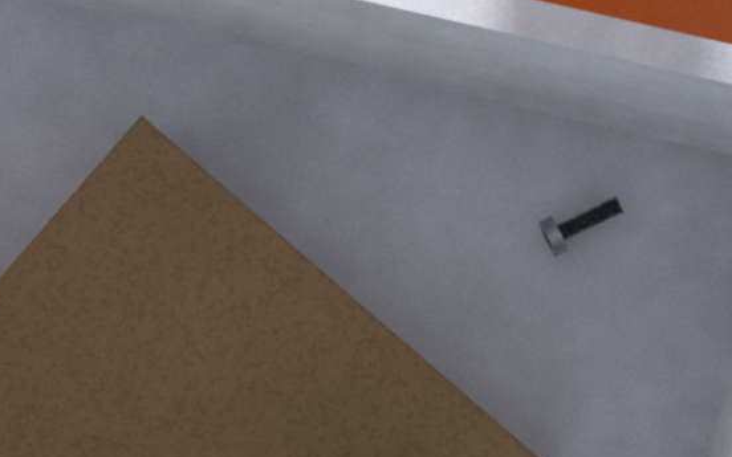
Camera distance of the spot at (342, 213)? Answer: 106.5 centimetres or so.
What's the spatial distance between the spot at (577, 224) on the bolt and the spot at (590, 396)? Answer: About 5 centimetres.
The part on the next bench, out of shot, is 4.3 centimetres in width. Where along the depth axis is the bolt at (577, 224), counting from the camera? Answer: About 105.5 centimetres.
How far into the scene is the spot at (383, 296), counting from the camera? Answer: Close to 106.3 centimetres.
